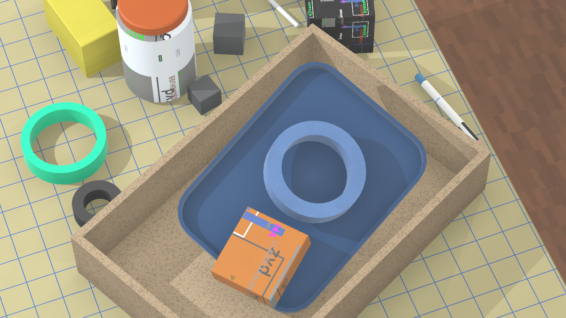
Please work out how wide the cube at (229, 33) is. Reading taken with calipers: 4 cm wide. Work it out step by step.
Real size = 4.0 cm (given)
There's nothing to calculate: the width is 4.0 cm.
